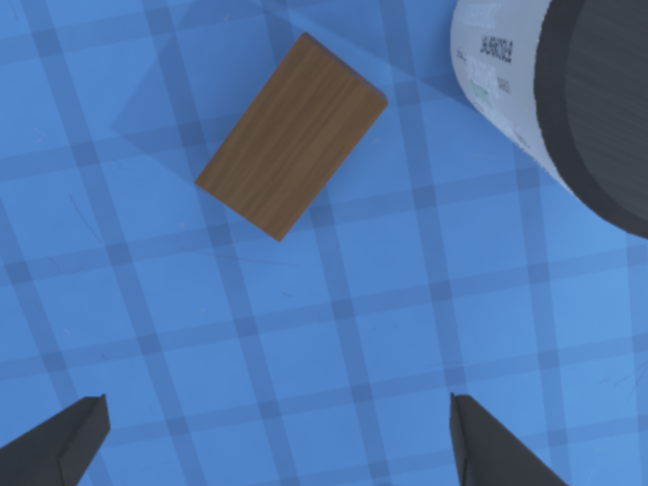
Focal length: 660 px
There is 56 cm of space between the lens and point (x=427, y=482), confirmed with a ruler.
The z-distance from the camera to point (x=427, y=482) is 56 cm.
